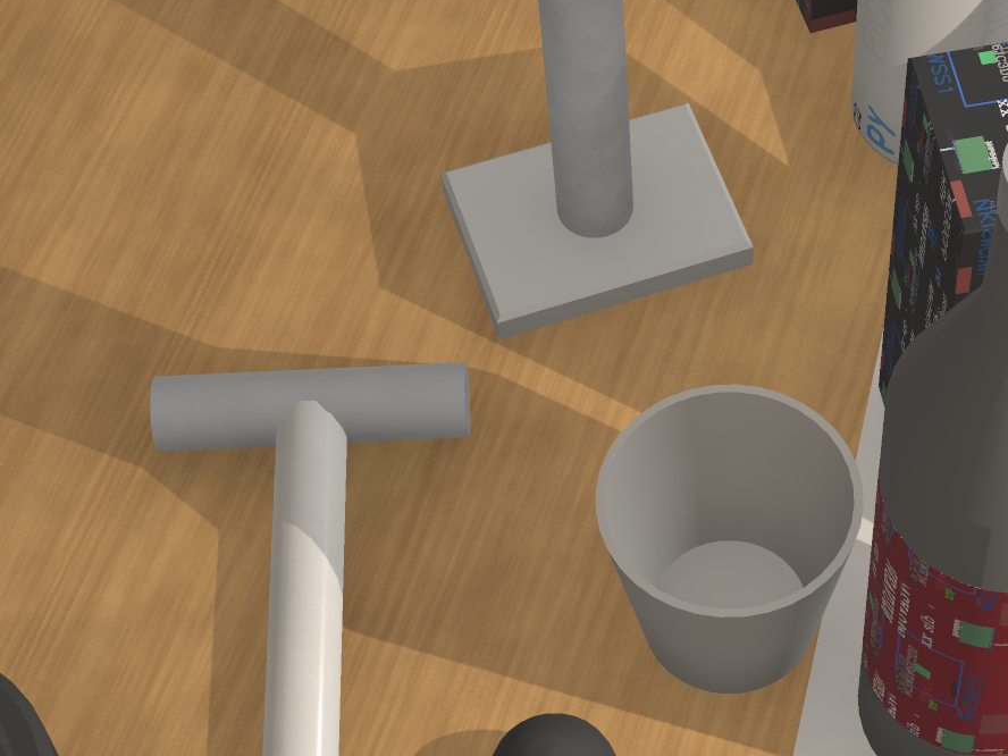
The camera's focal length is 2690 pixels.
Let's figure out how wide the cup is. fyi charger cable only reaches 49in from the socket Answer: Approximately 3in
